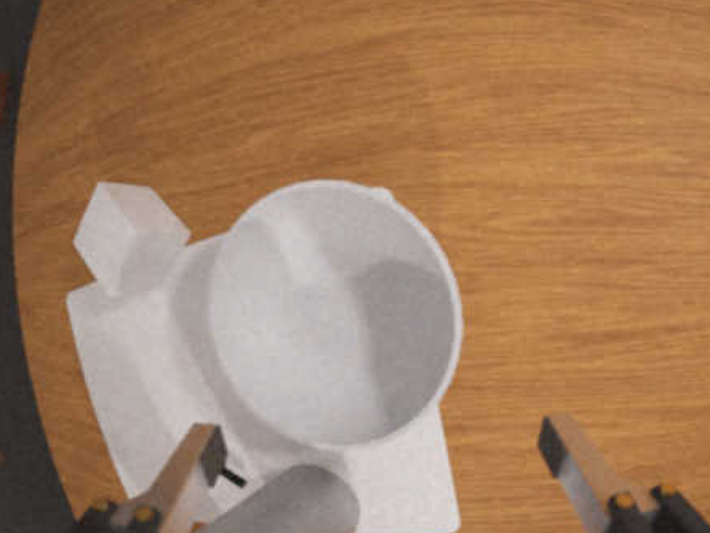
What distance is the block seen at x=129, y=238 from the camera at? 21.1 centimetres
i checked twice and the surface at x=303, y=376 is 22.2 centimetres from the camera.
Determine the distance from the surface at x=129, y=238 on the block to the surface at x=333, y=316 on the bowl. 12.9 centimetres
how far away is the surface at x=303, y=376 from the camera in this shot 22.2 centimetres
